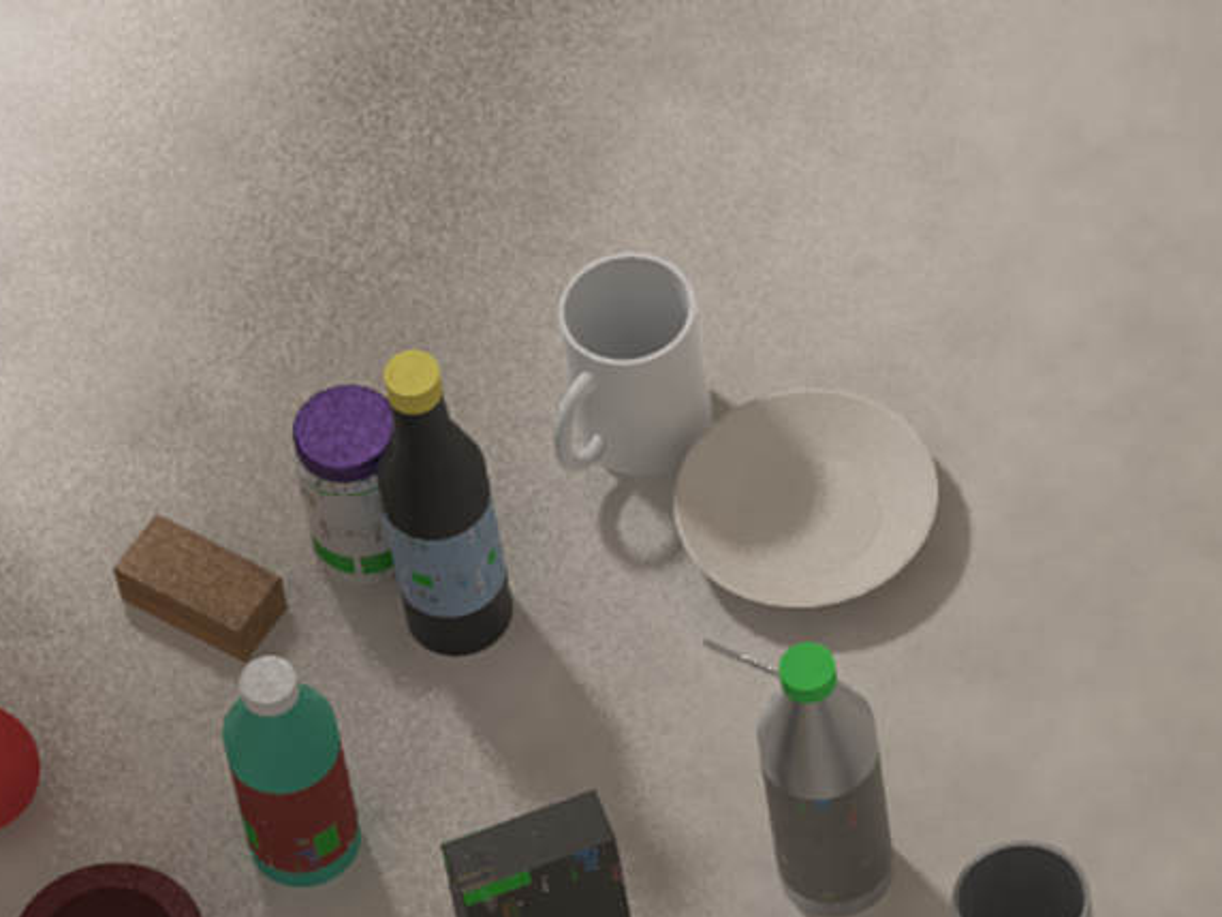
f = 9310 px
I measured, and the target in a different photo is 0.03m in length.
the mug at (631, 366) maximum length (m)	0.13
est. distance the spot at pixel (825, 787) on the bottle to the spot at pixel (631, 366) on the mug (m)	0.32
